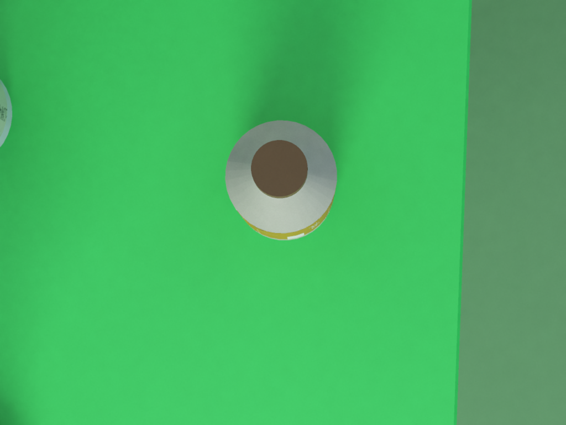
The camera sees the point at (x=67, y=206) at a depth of 902 millimeters.
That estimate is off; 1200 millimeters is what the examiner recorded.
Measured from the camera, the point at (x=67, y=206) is 1200 millimeters away.
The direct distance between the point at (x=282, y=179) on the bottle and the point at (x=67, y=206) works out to 270 millimeters.
